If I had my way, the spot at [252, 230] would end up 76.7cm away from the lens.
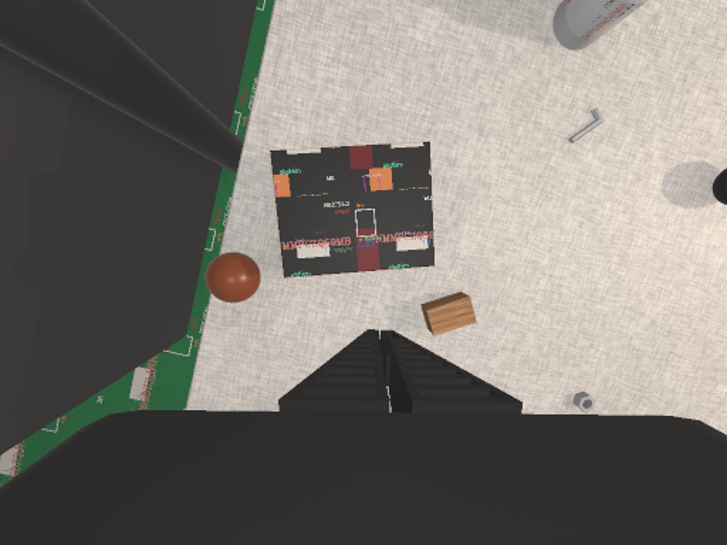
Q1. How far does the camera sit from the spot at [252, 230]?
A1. Its depth is about 26.7cm.

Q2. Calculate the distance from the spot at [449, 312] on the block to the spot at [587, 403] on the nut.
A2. It's about 18.7cm.

